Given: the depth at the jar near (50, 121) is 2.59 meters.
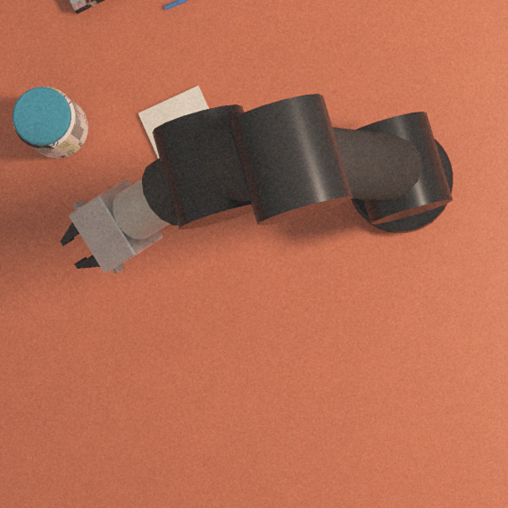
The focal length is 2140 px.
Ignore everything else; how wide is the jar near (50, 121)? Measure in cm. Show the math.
Distance from the camera ≈ 259.0 cm (your figure)
Endpoints: (33, 148), (67, 96)
Apparent size = √((67 - 33)² + (148 - 96)²) = 62 px
Physical size = distance from the camera · apparent size / focal length = 259.0 · 62 / 2140 = 7.5 cm
